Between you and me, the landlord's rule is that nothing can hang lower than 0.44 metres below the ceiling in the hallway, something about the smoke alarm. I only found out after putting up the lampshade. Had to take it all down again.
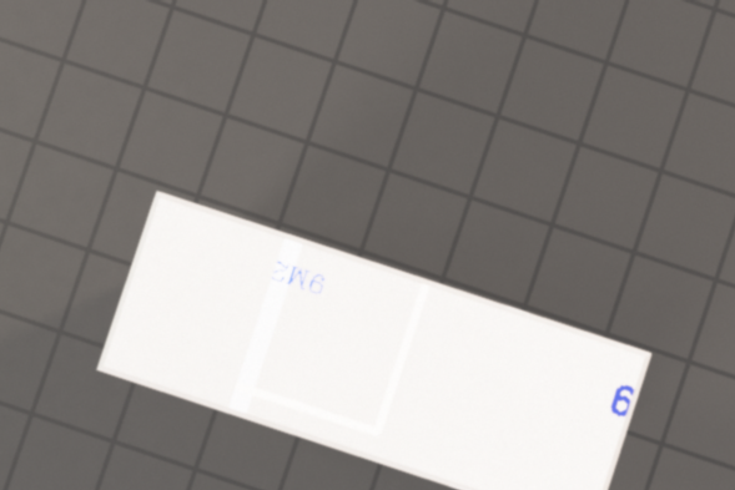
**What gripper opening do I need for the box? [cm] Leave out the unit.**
2.5

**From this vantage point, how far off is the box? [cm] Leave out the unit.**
23.1

